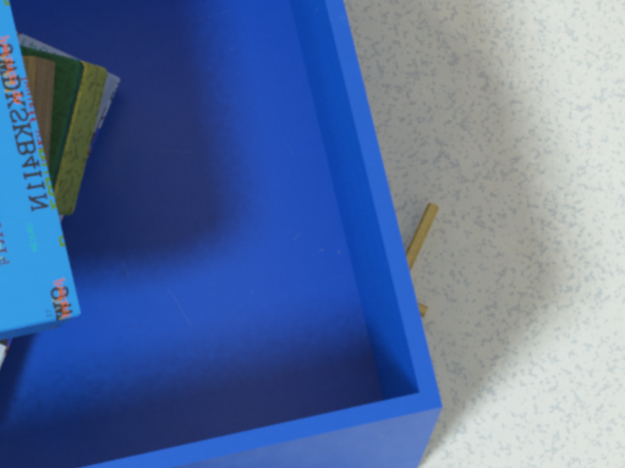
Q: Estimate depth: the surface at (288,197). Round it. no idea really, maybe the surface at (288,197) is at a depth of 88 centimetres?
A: 75 centimetres.
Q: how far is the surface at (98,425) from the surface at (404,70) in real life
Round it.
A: 21 centimetres.
